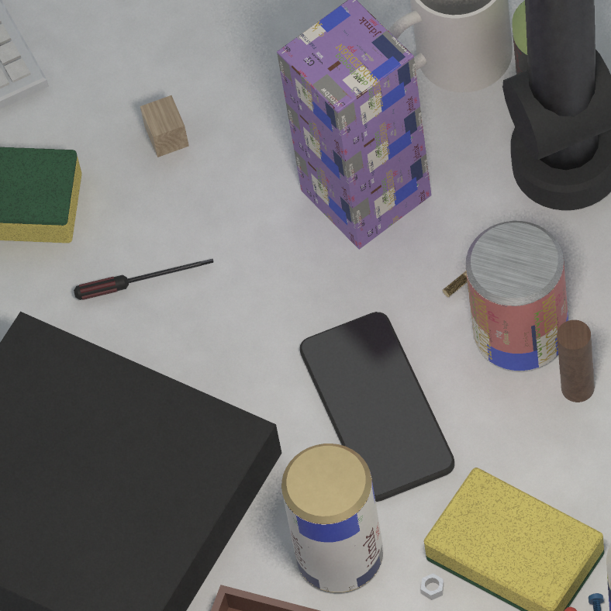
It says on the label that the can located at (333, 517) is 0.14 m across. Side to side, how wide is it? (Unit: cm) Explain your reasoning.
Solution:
Real size = 14.0 cm (from the question)
So the width is 14.0 cm.
